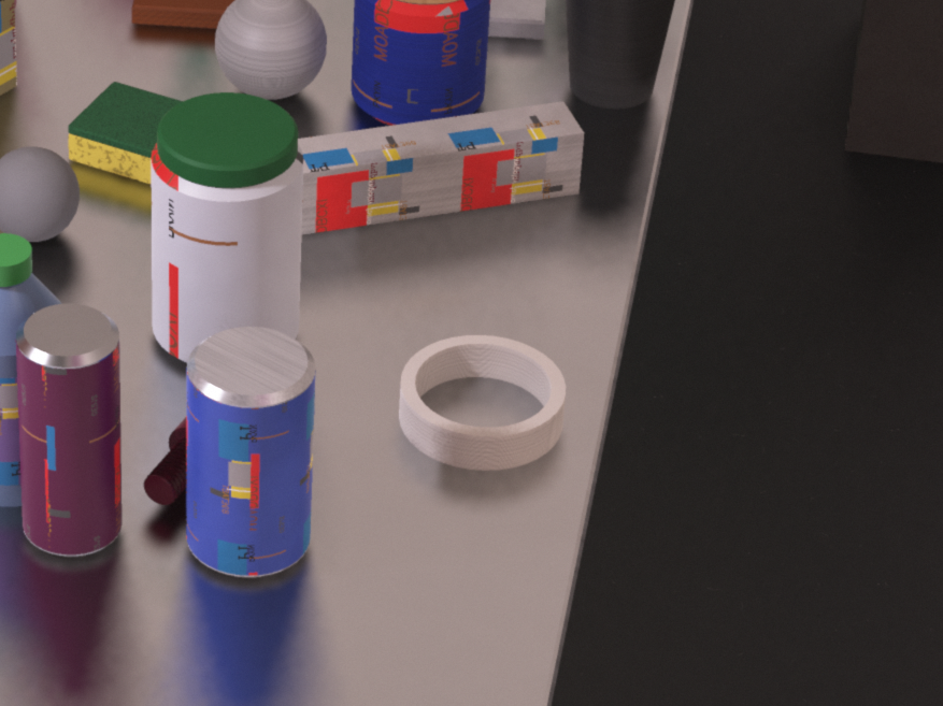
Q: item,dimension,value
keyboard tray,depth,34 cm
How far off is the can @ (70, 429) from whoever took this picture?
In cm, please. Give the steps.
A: Physical span: about 5.2 cm
Edge pixels: (19, 431), (119, 429)
Apparent span = sqrt((119 - 19)^2 + (431 - 429)^2) = 100 px
Focal length: about 3220 px
Distance = focal length * physical span / apparent span = 3220 * 5.2 / 100 = 167.4 cm
